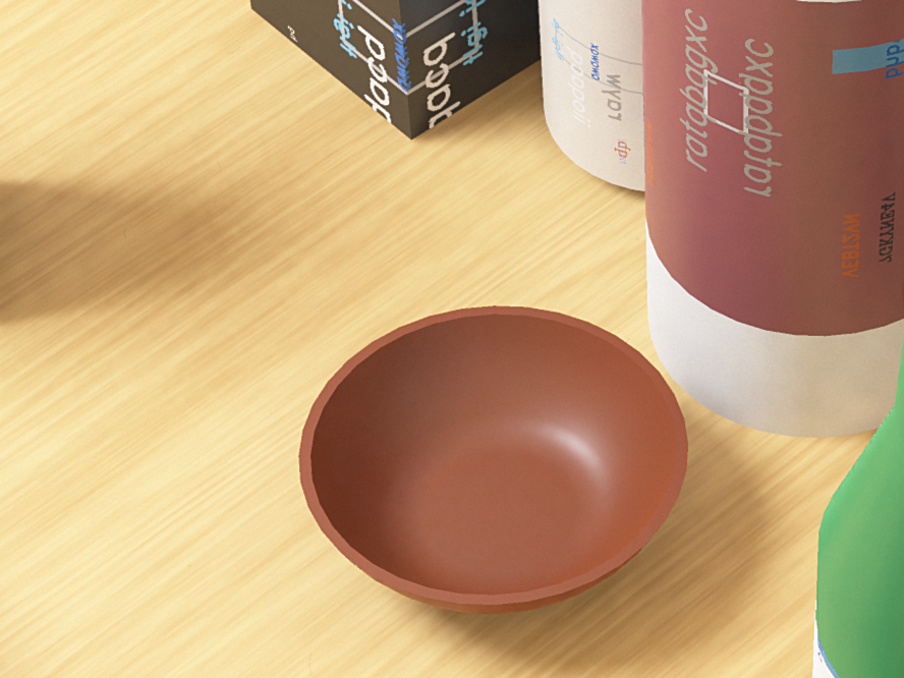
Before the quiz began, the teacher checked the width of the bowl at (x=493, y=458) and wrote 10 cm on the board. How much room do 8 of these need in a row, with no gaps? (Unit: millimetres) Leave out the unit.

800

